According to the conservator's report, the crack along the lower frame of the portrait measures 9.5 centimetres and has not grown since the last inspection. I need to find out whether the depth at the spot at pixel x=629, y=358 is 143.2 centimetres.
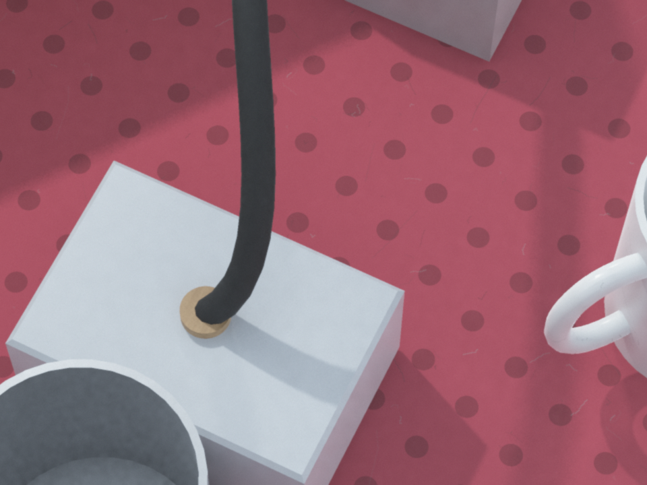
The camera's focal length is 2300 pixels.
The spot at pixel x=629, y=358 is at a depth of 90.9 centimetres.
